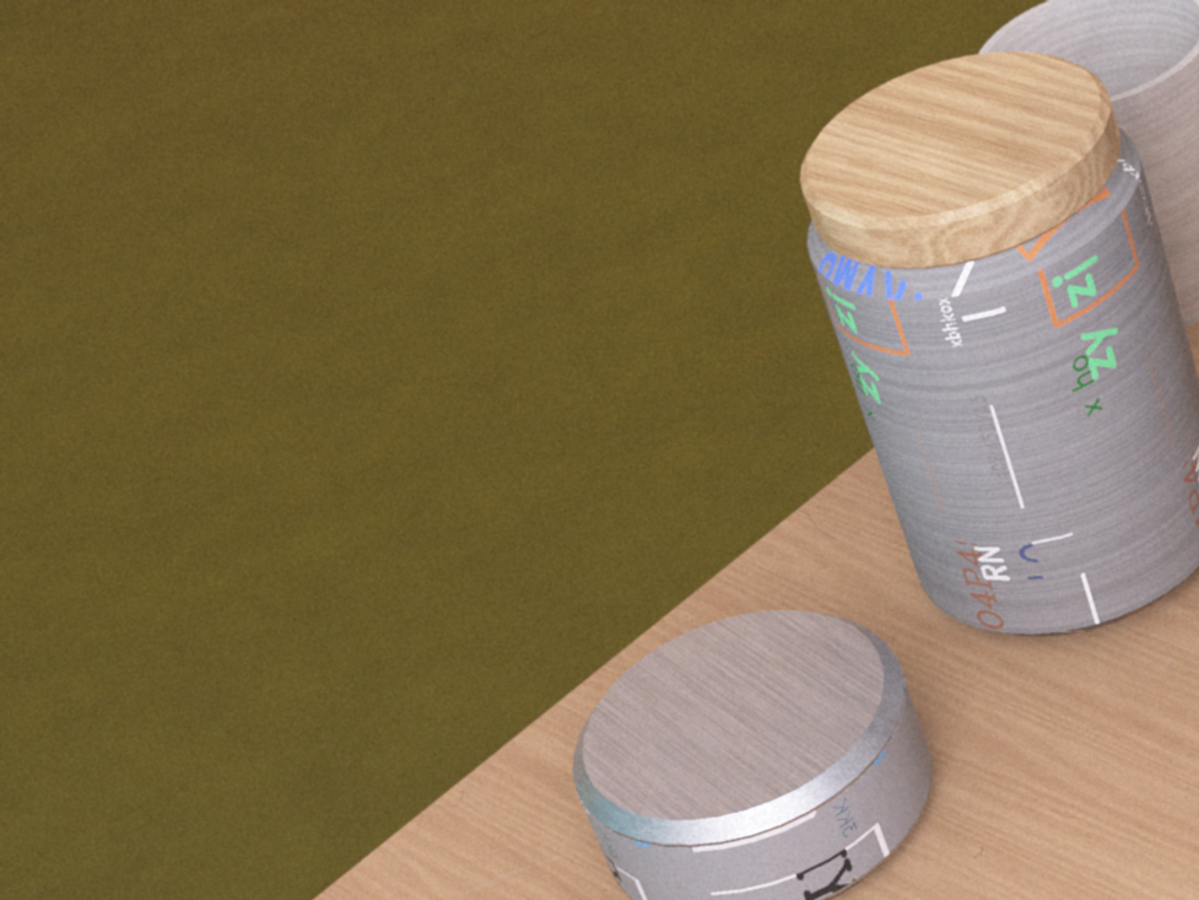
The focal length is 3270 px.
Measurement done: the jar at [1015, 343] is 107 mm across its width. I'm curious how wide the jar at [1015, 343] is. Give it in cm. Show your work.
True span ≈ 10.7 cm (your figure)
So the width is 10.7 cm.
